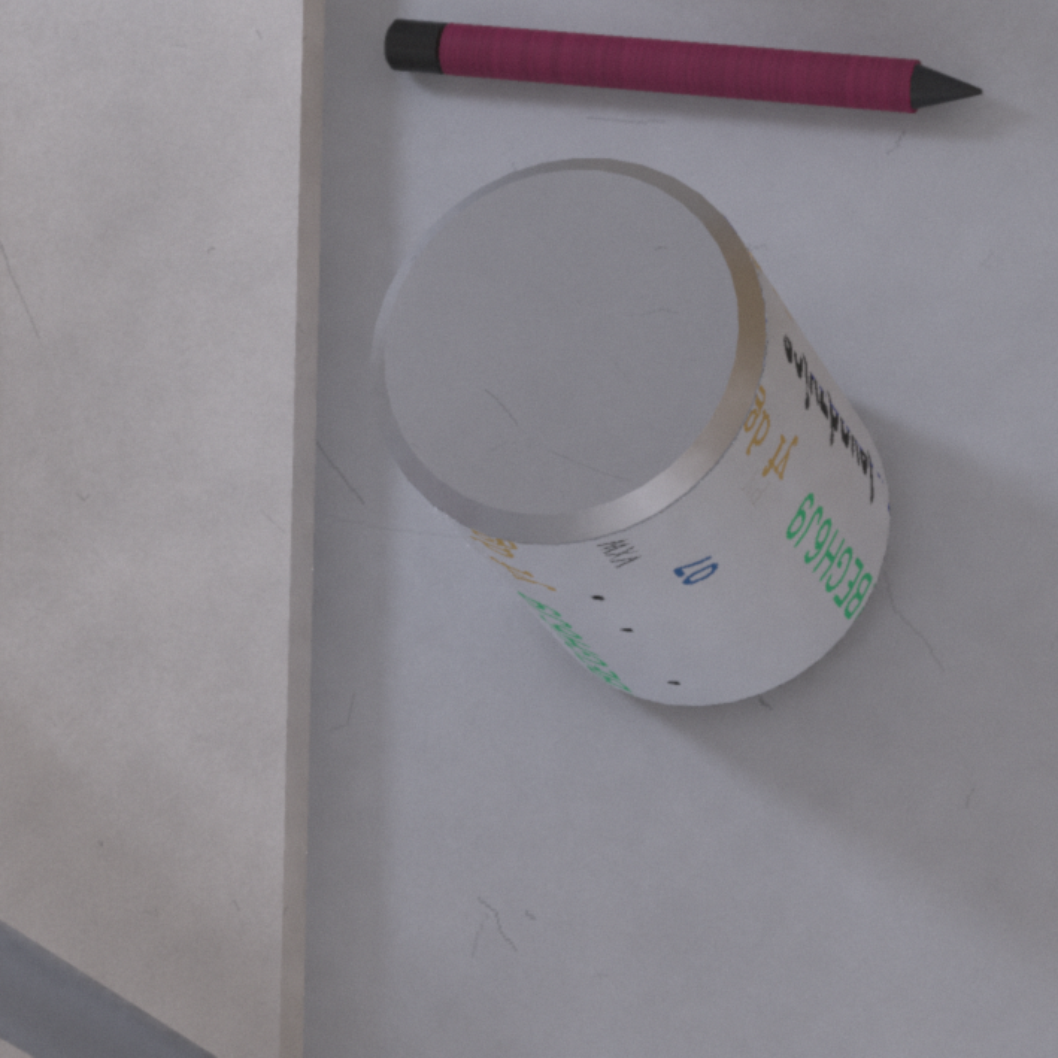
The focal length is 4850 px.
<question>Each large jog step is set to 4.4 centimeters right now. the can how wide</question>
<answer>It's about 7.3 centimeters across.</answer>
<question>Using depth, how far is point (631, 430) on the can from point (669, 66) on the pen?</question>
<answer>Roughly 15.5 centimeters.</answer>
